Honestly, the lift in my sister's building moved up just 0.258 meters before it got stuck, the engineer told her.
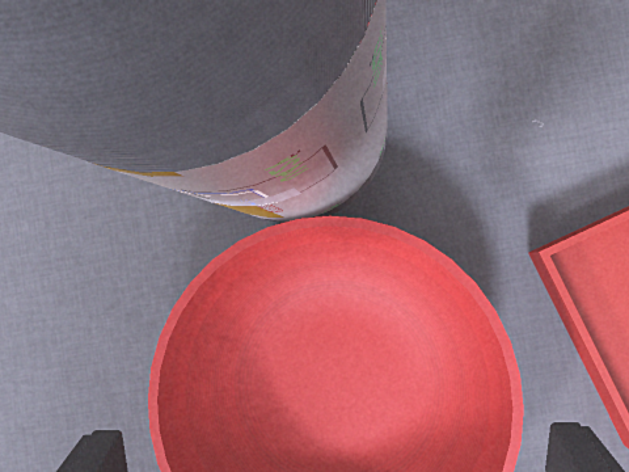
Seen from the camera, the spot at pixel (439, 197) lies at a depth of 0.197 meters.
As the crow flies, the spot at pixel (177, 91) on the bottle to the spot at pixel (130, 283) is 0.163 meters.
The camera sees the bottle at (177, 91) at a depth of 0.06 meters.
